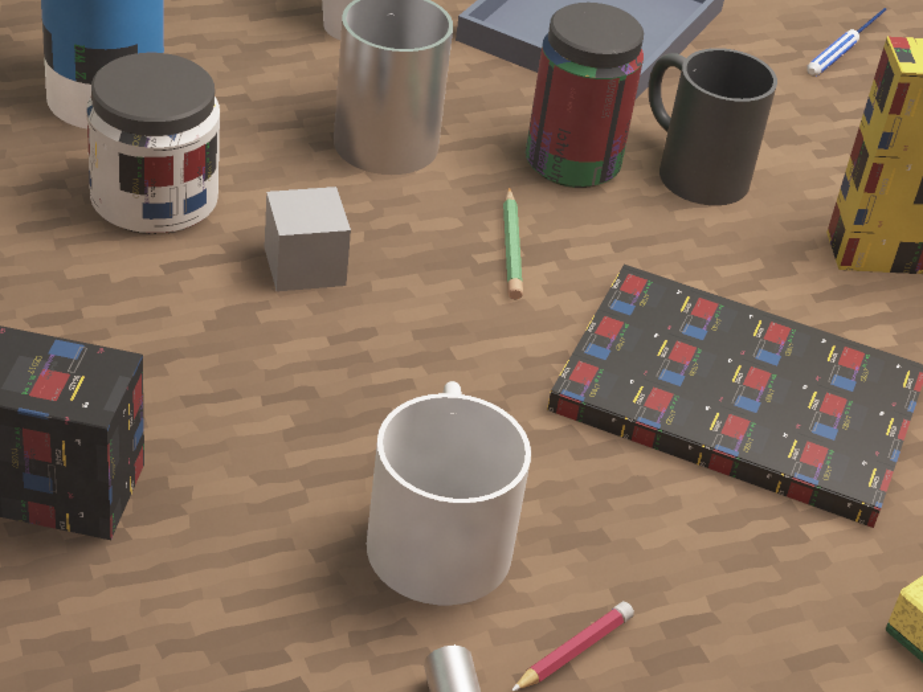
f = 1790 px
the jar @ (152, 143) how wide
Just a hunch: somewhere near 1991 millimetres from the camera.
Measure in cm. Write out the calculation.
Distance from the camera ≈ 121.5 cm
Opposite edges: (88, 143), (219, 143)
Size in pixels = 219 - 88 = 131 px
True size = distance from the camera · size in pixels / focal length = 121.5 · 131 / 1790 = 8.9 cm
